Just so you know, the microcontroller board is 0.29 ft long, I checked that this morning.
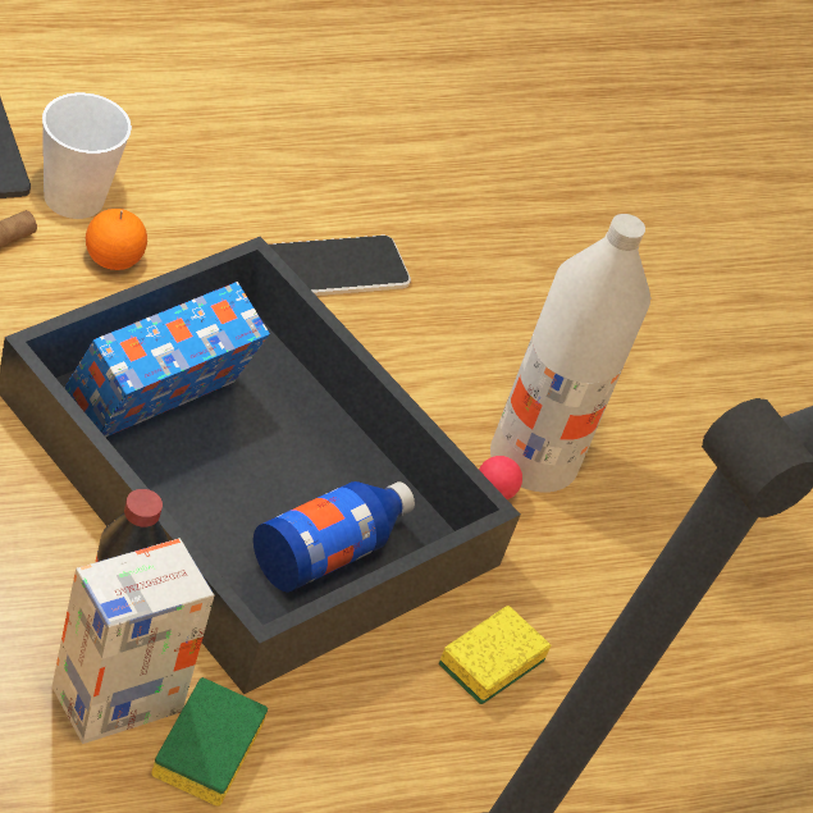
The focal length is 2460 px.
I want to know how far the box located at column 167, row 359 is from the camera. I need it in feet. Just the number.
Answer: 7.4
